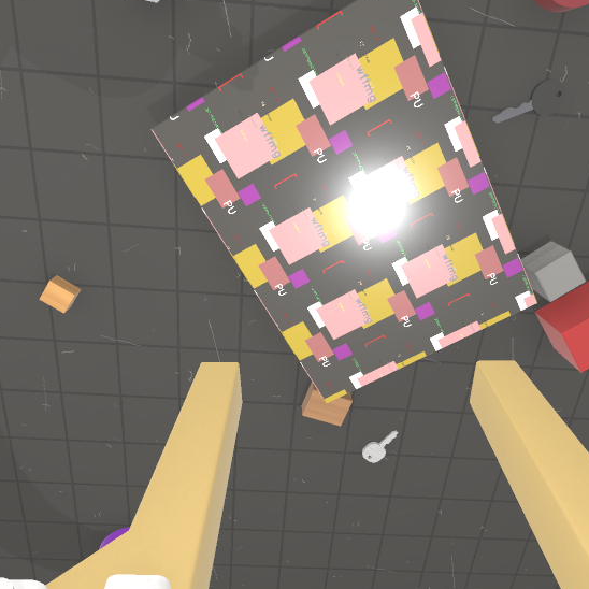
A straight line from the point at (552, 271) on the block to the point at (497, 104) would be 14 cm long.
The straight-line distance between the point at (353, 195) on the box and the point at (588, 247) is 22.9 cm.
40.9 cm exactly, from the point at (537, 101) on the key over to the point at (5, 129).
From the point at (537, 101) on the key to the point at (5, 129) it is 40.9 cm.
